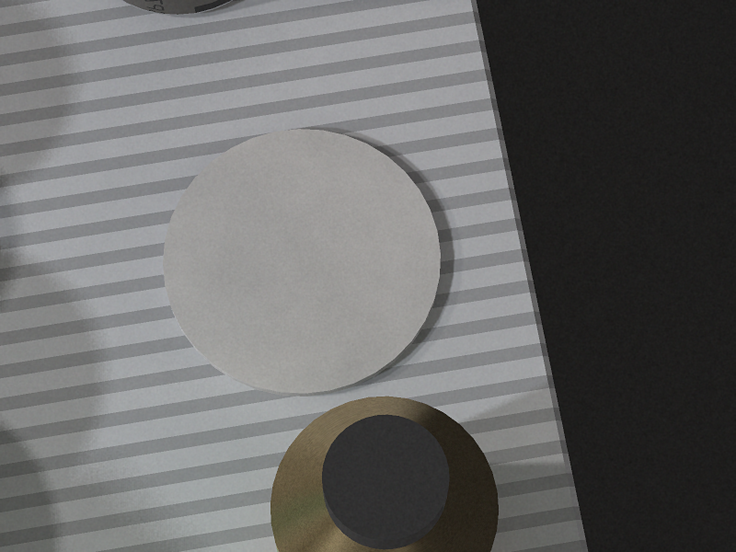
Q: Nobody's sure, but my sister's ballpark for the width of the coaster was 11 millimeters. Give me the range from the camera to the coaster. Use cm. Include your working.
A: True span ≈ 8.6 cm
Edge pixels: (163, 262), (440, 262)
Apparent span = 440 − 163 = 277 px
Focal length ≈ 1940 px
Depth = focal length × true span ÷ apparent span = 1940 × 8.6 ÷ 277 = 60.2 cm
